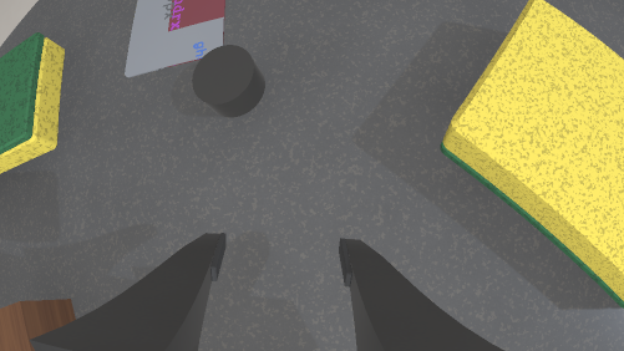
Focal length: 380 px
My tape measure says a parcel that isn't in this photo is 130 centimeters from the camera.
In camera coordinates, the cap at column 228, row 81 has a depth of 13.6 centimeters.
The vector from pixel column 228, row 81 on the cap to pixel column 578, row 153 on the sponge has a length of 12.2 centimeters.
